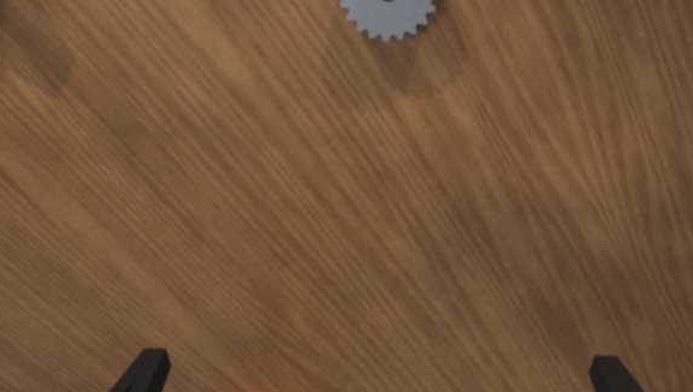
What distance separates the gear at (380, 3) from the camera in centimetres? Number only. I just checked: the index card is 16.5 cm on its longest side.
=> 24.1
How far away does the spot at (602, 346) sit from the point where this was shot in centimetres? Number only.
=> 37.6
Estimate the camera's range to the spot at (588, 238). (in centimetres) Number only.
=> 32.6
